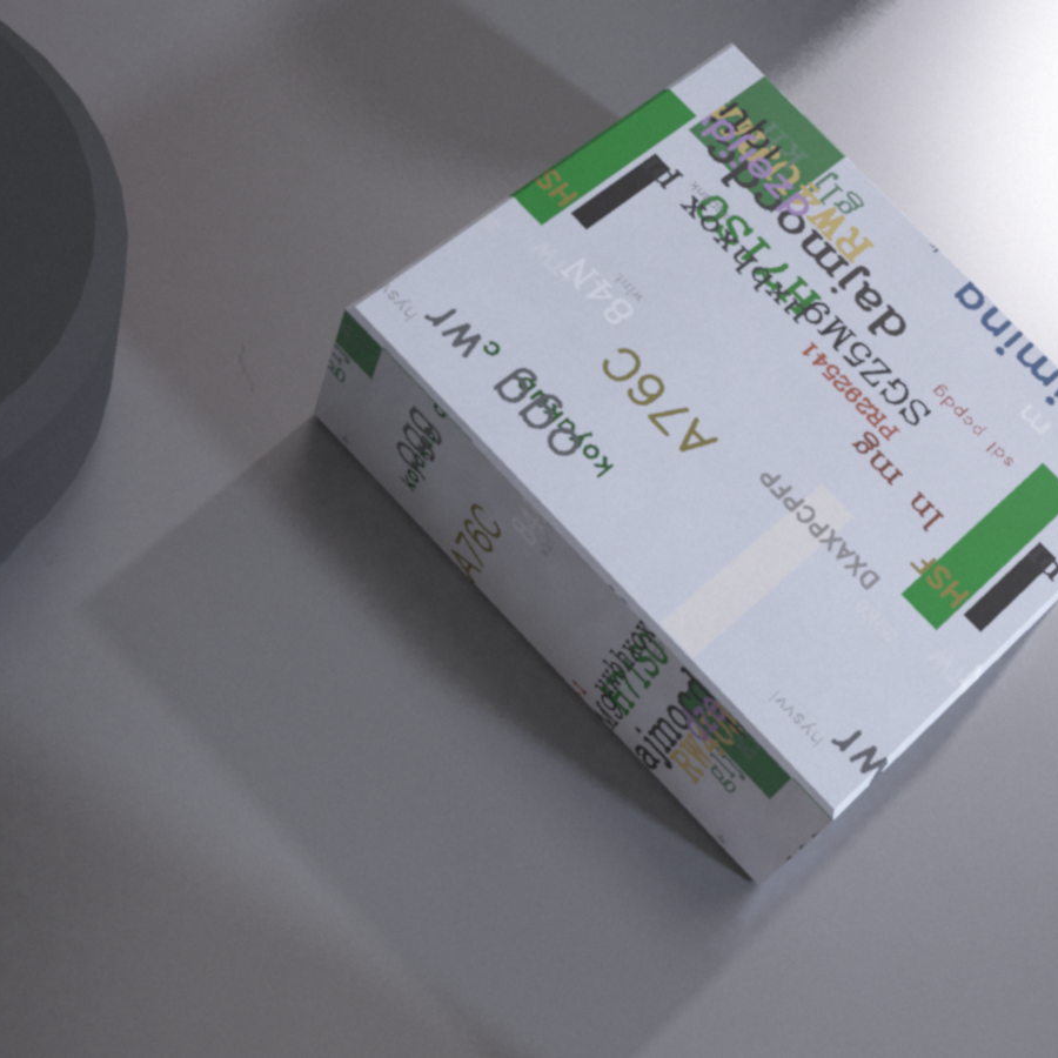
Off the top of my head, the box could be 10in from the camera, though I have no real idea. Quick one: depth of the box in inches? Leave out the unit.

11

